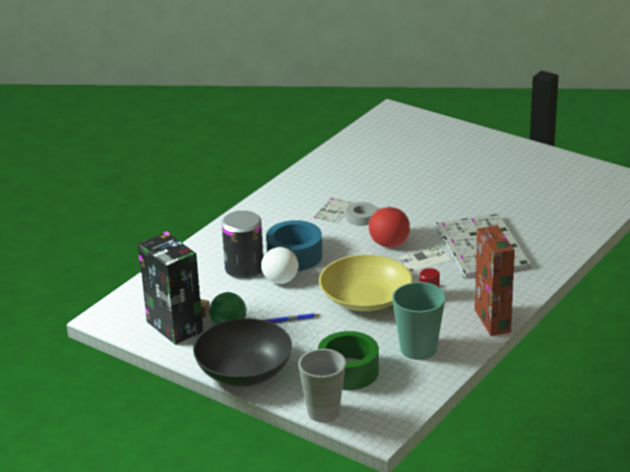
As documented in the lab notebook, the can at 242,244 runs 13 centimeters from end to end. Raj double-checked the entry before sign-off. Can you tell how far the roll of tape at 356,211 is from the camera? The depth is 315 centimeters.
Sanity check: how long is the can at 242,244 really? That's given as 13 centimeters.
